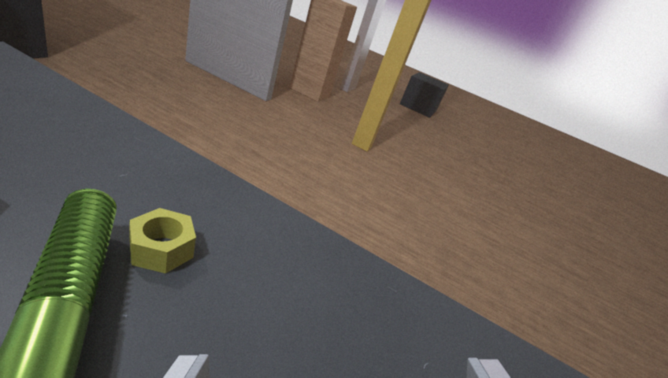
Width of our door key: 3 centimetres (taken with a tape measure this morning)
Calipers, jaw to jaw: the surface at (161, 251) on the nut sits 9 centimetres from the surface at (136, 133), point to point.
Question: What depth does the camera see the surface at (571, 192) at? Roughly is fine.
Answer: 168 centimetres

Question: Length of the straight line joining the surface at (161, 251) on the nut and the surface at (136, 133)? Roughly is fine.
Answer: 9 centimetres

